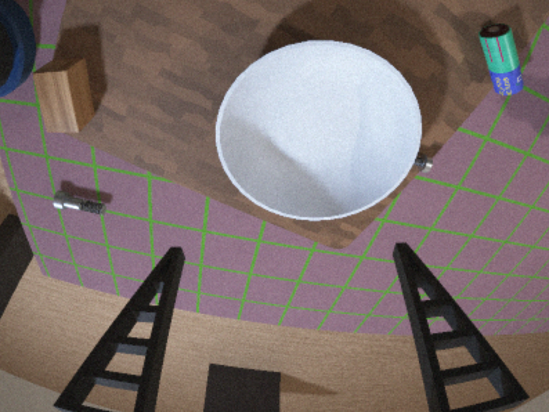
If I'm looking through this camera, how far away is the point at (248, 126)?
about 257 millimetres
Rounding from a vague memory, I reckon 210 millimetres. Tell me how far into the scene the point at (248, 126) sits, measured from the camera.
about 257 millimetres
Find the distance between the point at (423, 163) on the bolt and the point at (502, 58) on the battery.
about 111 millimetres
